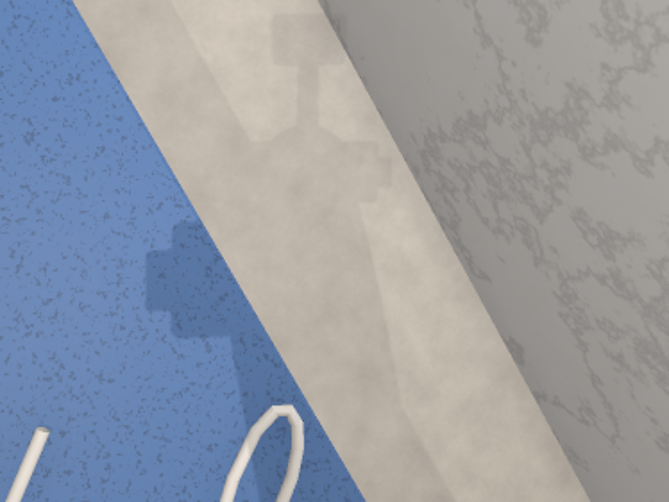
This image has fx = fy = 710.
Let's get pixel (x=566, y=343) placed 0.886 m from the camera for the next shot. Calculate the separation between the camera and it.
0.949 m
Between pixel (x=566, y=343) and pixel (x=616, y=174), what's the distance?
0.357 m
